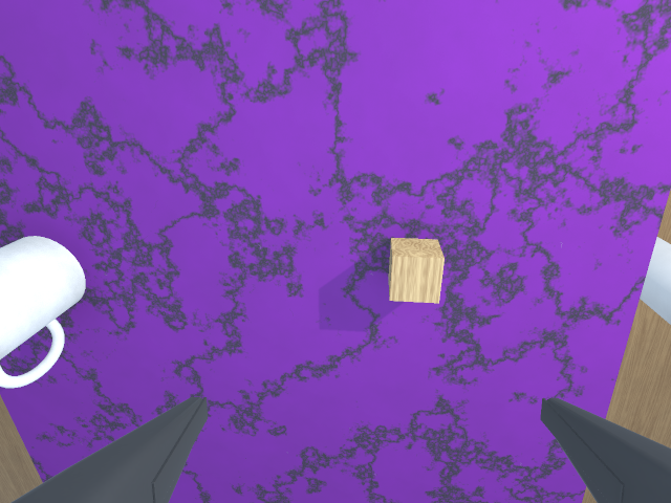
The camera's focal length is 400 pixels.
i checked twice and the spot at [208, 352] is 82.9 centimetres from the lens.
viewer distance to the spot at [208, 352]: 82.9 centimetres.
